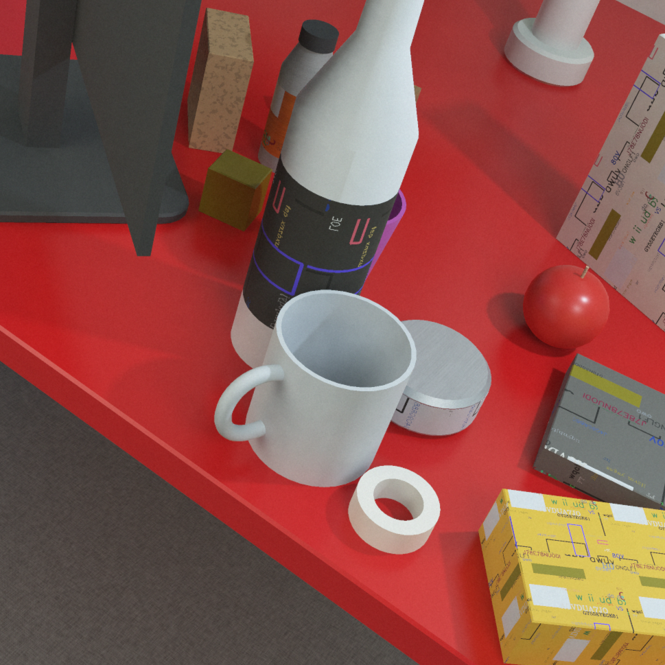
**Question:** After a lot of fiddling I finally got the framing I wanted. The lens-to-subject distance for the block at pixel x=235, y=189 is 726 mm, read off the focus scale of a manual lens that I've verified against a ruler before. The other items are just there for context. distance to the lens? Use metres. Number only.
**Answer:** 0.726

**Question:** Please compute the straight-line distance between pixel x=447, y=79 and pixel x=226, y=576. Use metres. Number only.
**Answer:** 0.711

